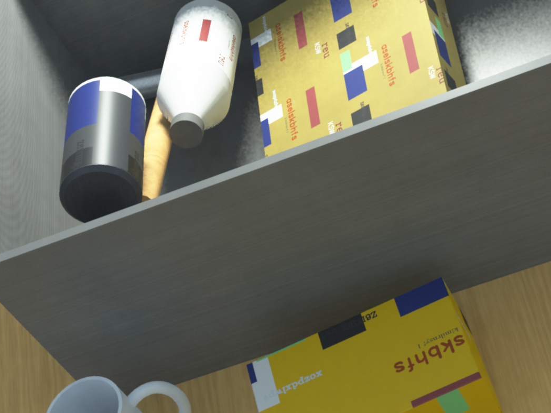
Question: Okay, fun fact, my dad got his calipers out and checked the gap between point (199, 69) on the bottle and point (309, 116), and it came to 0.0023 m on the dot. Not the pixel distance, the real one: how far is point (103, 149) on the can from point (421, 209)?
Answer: 0.256 m

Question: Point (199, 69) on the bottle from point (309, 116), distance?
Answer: It looks closer to 0.107 m, so I'd double-check that 0.0023 m.

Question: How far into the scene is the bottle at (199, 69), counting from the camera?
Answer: 1.363 m

